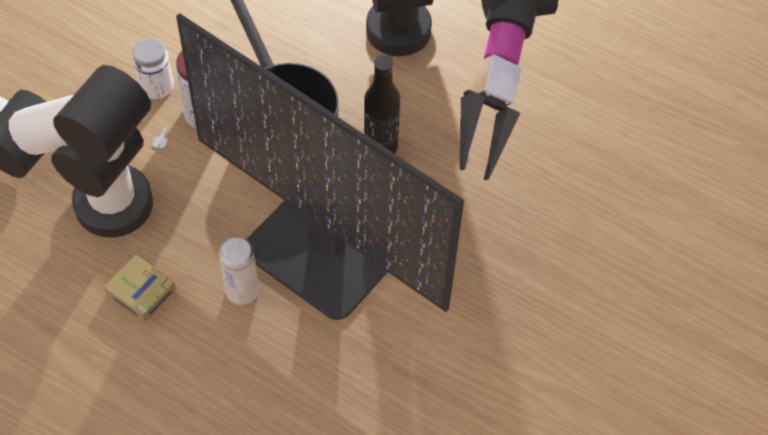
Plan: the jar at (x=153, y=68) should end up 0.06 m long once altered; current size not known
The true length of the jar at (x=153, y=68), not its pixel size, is 0.11 m.
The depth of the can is 1.95 m.
